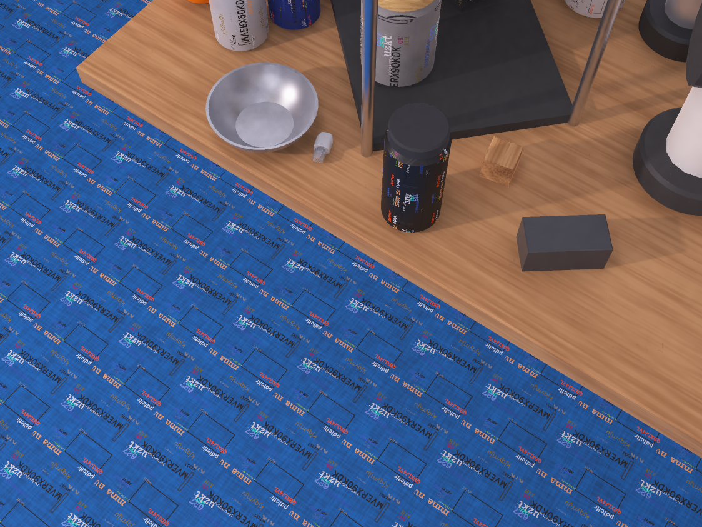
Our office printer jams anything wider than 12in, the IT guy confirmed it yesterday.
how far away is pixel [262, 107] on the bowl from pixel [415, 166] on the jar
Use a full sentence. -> From pixel [415, 166] on the jar to pixel [262, 107] on the bowl it is 10.2in.
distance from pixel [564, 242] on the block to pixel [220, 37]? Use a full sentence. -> Measured point to point, pixel [564, 242] on the block and pixel [220, 37] are 18.3in apart.
